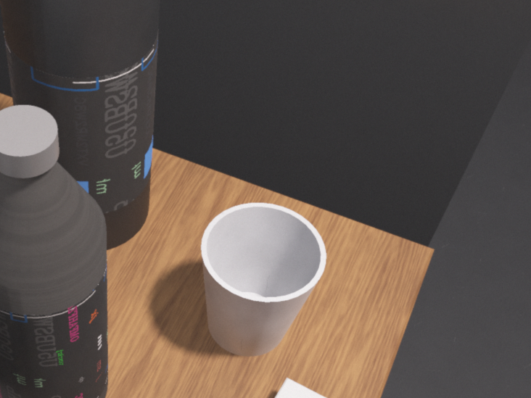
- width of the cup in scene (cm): 6.8
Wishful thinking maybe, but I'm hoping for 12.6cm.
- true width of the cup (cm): 6.8
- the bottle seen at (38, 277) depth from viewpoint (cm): 39.6
